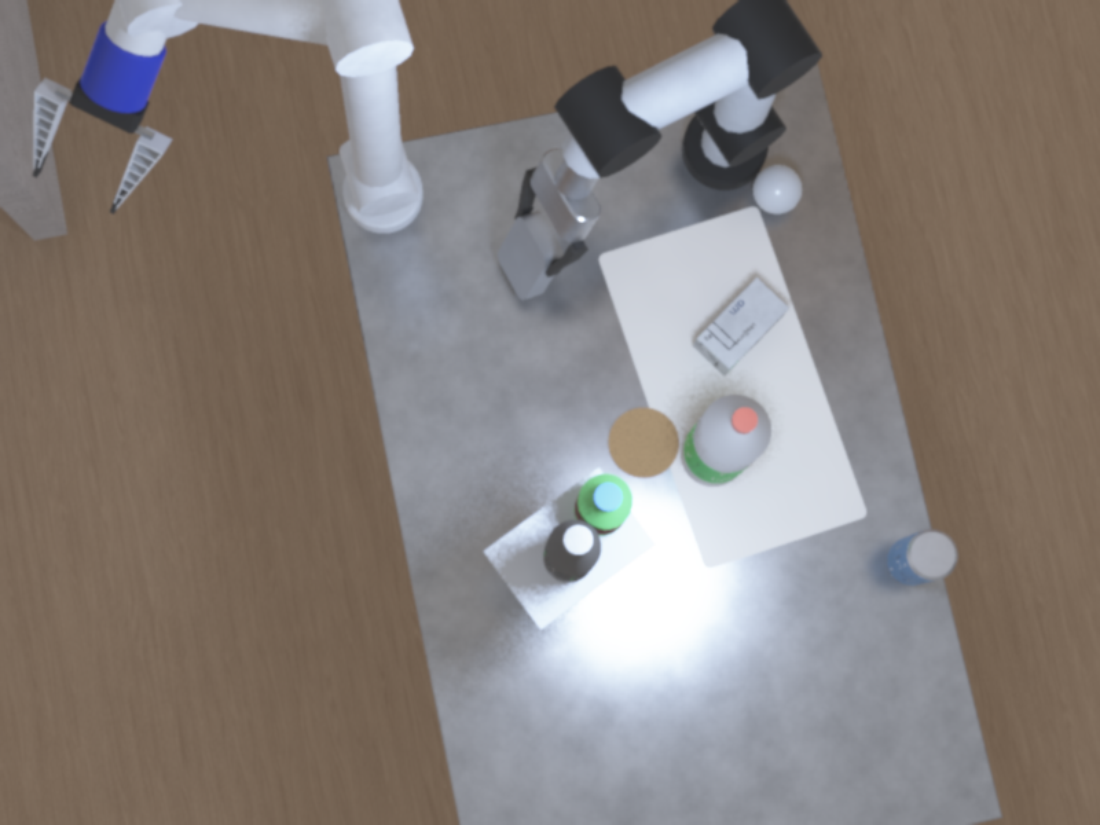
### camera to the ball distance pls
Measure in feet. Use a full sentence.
The camera depth at the ball is 7.8 ft.

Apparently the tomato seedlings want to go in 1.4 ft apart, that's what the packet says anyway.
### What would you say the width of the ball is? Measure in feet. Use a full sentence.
The span of the ball from edge to edge is 0.2 ft.

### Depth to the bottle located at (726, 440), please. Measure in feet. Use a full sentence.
Measured from the camera, the bottle located at (726, 440) is 7 ft away.

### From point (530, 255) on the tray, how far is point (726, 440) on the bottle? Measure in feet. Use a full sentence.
The distance from point (530, 255) on the tray to point (726, 440) on the bottle is 1.3 ft.

